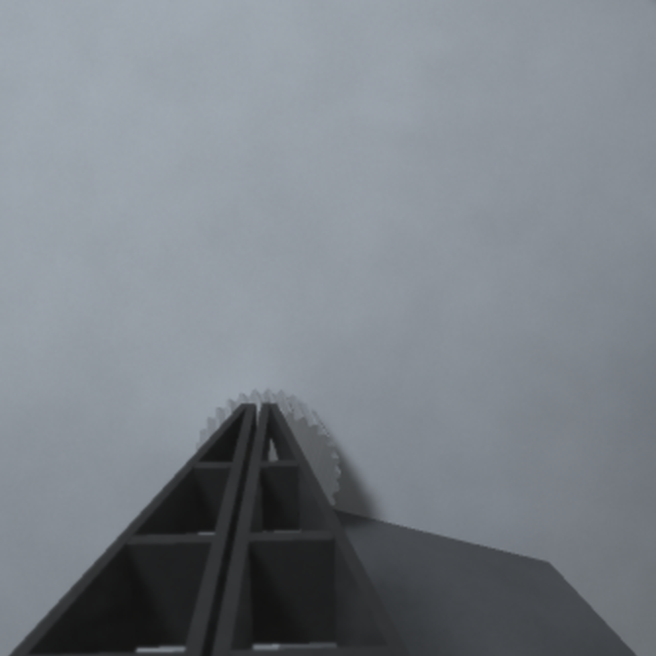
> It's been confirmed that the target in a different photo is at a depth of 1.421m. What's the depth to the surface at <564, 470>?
0.214m.
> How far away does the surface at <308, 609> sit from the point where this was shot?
0.082m.
